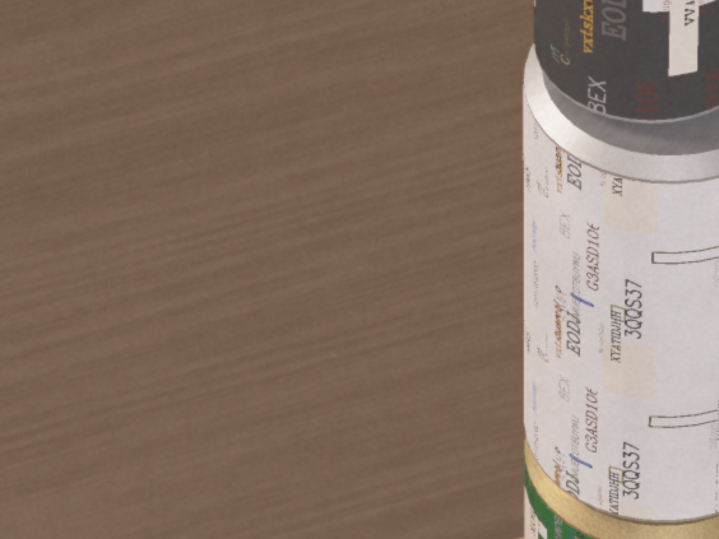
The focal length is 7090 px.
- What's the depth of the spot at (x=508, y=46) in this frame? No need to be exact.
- about 3.3 m
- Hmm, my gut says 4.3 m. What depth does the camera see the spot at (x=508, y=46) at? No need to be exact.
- about 3.3 m
